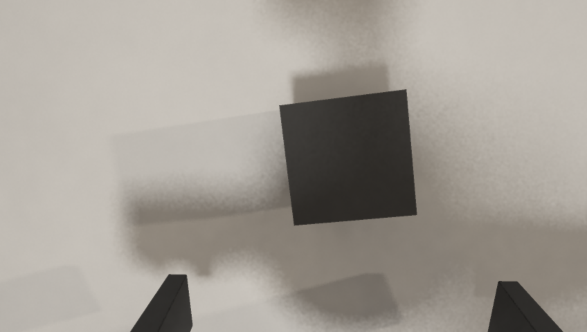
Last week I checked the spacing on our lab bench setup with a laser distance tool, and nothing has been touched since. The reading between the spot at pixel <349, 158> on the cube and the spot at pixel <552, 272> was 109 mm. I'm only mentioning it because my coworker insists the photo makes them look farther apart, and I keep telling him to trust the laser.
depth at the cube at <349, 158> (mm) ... 124
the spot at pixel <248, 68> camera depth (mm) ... 165
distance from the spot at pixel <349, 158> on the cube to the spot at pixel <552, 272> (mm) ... 109
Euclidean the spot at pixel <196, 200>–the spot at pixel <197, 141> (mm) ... 27
